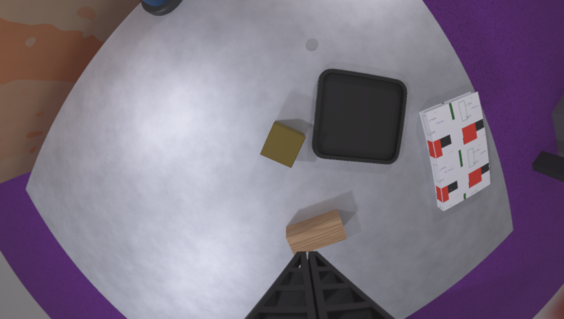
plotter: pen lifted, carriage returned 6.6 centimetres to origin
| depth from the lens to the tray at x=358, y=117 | 39 centimetres |
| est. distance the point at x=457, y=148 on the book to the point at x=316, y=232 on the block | 32 centimetres |
